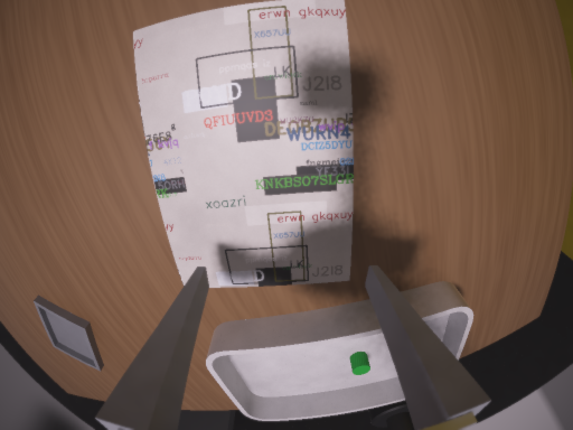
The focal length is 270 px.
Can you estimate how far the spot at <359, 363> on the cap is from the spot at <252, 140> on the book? 9.5 inches
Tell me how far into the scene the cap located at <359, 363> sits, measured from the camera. 9.8 inches
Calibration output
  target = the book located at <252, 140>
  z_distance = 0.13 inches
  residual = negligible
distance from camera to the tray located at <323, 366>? 10.8 inches
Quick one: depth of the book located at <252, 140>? Roughly 6.2 inches. The 0.13 inches figure must have the wrong number or unit.
